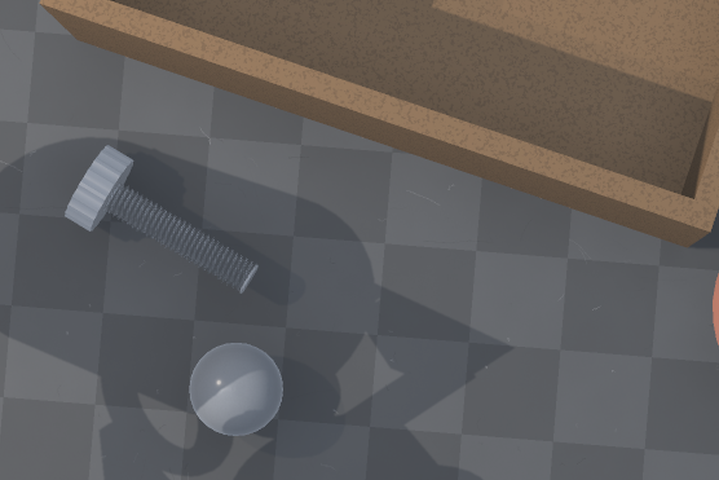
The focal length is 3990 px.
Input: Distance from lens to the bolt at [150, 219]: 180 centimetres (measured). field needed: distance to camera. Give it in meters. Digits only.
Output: 1.8
